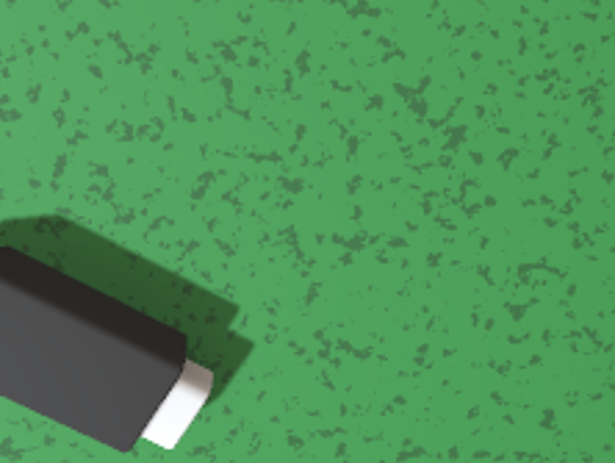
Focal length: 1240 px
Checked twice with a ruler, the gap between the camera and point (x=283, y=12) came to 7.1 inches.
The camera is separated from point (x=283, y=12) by 7.1 inches.
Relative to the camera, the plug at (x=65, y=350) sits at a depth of 7.6 inches.
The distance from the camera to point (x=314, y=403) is 8.4 inches.
